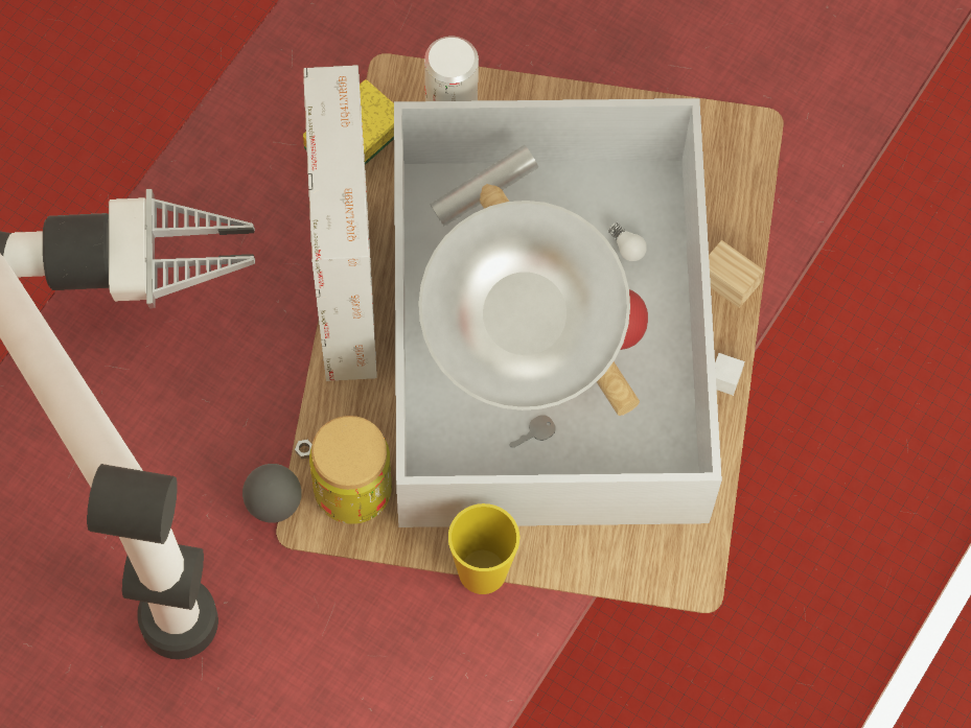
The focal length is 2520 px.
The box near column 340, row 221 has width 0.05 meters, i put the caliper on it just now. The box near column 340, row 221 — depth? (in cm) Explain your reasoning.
Physical span = 5.0 cm (given)
Edges: (311, 224), (367, 221)
Span in pixels = sqrt((367 - 311)^2 + (224 - 221)^2) = 56 px
Distance = focal length * physical span / span in pixels = 2520 * 5.0 / 56 = 225.0 cm
